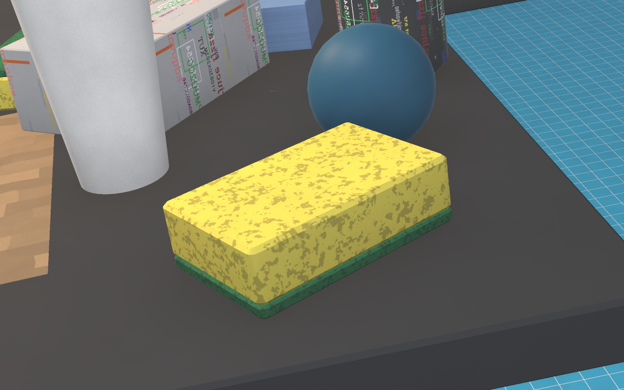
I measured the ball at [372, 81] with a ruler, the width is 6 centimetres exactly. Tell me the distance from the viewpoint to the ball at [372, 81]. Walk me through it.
Actual size = 6.0 cm (as stated)
Edge pixels: (309, 72), (435, 87)
Size in pixels = √((435 - 309)² + (87 - 72)²) = 127 px
Focal length ≈ 1050 px
Depth = focal length · actual size / size in pixels = 1050 · 6.0 / 127 = 49.6 cm
